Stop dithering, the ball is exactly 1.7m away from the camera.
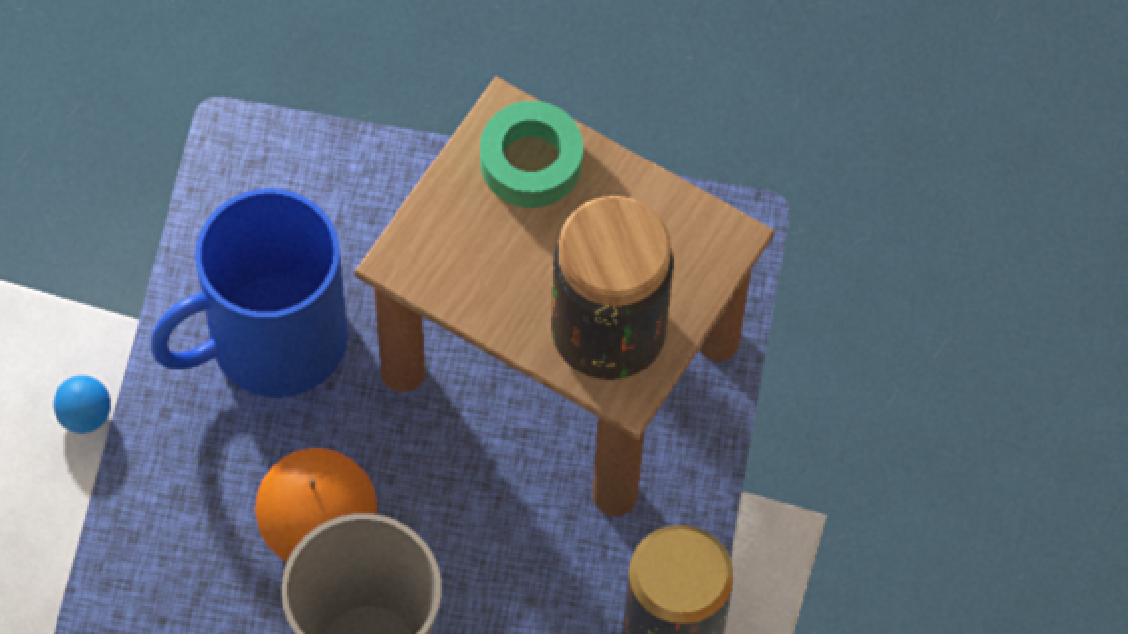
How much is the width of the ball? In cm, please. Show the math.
Distance from the camera ≈ 170.0 cm (given)
Edges: (54, 404), (110, 404)
Apparent size = 110 - 54 = 56 px
Focal length ≈ 3170 px
Real size = distance from the camera * apparent size / focal length = 170.0 * 56 / 3170 = 3.0 cm
